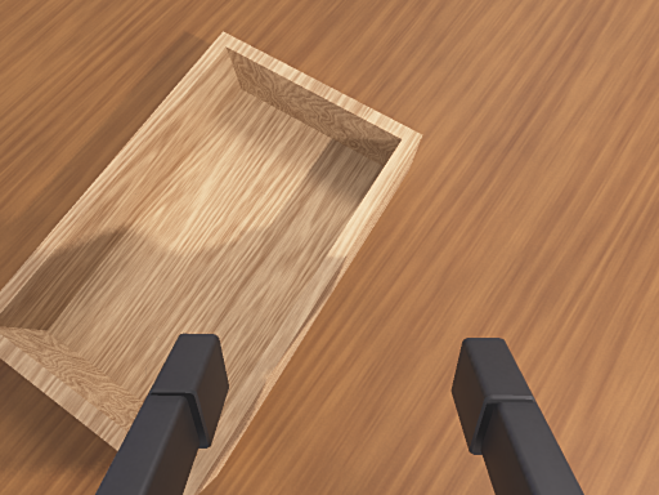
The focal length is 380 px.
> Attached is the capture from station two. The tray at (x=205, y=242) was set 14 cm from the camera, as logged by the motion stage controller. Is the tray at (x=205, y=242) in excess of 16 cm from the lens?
nope
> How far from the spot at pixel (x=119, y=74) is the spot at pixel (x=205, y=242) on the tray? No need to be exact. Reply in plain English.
Straight line: 9 cm.
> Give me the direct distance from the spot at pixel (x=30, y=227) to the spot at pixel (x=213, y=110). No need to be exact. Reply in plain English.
I get 8 cm.
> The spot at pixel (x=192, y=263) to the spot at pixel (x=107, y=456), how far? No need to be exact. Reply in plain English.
7 cm
